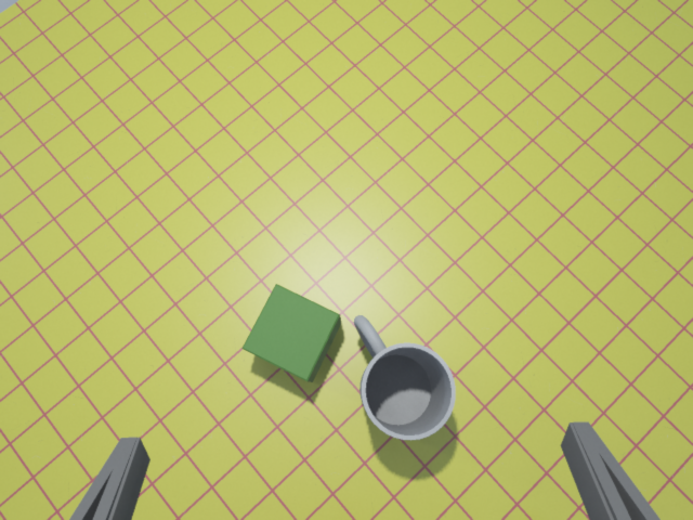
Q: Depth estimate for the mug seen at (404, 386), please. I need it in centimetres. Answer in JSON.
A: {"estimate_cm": 46.8}
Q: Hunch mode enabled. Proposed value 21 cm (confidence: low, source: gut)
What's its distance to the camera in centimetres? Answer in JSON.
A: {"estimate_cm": 46.8}
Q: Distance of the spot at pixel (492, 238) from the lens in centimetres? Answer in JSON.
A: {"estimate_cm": 50.5}
